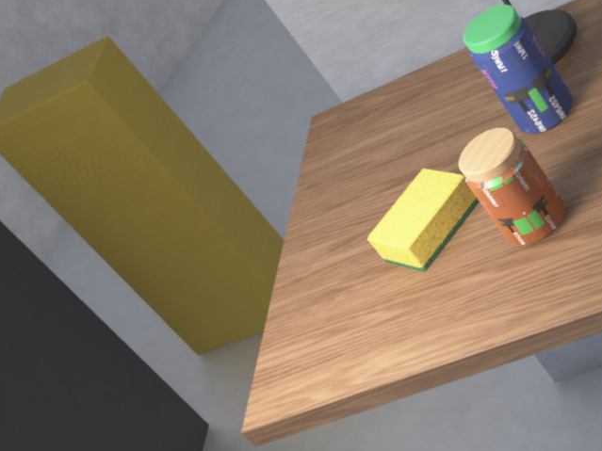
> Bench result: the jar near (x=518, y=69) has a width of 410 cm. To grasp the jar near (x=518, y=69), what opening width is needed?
I think there's been a mix-up: it looks like 7 cm, not 410 cm.
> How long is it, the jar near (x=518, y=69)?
15 cm
